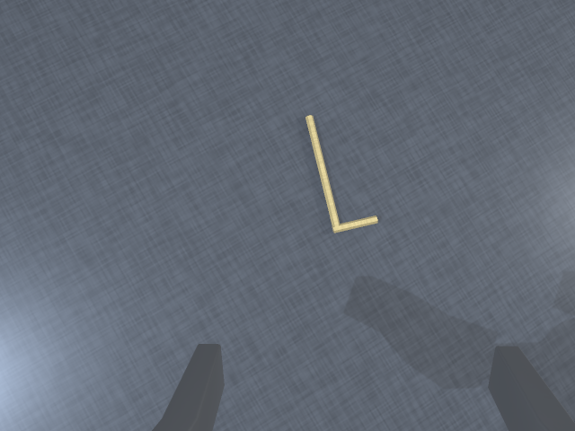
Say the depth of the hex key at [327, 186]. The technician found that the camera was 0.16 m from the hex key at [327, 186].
That's 0.16 m.
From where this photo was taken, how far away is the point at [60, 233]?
The camera is 0.156 m from the point at [60, 233].
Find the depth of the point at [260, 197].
The camera is 0.161 m from the point at [260, 197].
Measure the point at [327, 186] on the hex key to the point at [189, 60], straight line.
I get 0.068 m.
